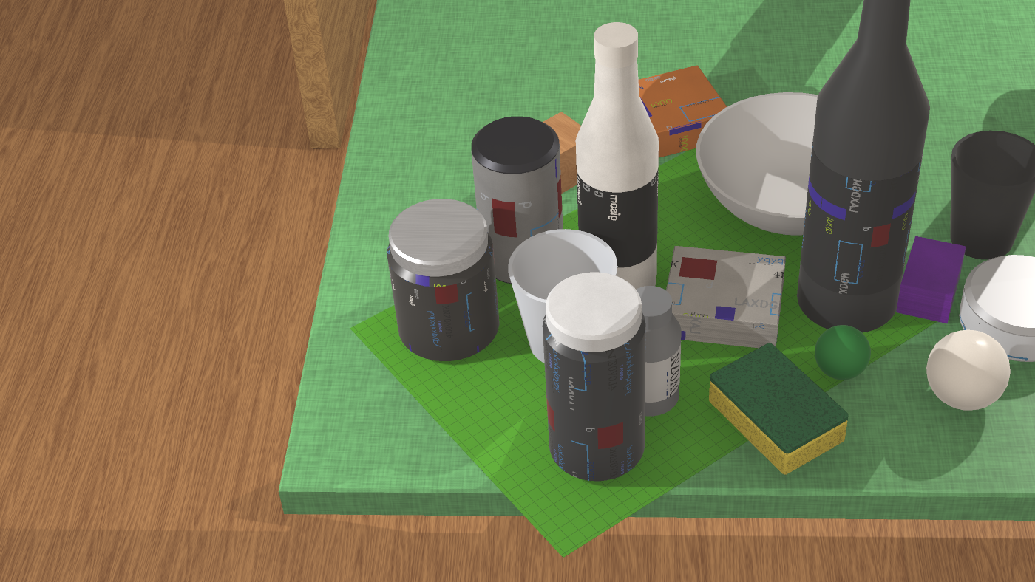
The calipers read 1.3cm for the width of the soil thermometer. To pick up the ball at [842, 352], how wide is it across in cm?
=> 3.9cm.
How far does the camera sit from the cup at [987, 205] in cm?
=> 117.9cm.
